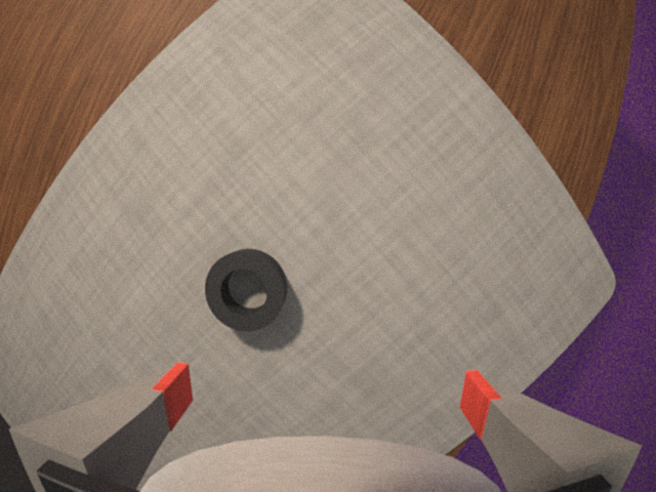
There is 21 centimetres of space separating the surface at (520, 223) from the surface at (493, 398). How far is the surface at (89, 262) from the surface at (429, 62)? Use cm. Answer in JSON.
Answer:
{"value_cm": 35.8}
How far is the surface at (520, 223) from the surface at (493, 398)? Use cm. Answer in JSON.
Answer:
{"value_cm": 21}
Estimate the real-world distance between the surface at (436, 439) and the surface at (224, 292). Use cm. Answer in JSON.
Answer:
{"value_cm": 24}
